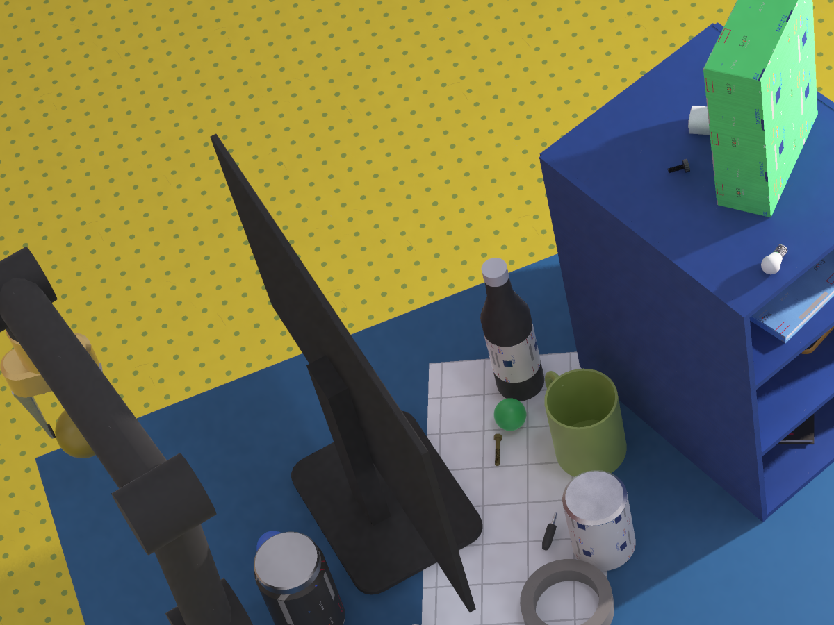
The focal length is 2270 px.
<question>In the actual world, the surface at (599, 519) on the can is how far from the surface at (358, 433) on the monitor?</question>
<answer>0.29m.</answer>
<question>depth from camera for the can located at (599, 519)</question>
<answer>2.55m.</answer>
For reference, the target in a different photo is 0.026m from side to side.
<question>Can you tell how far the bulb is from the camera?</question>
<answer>2.34m.</answer>
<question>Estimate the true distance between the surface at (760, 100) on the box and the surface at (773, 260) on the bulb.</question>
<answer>0.18m.</answer>
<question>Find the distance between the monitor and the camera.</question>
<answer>2.58m.</answer>
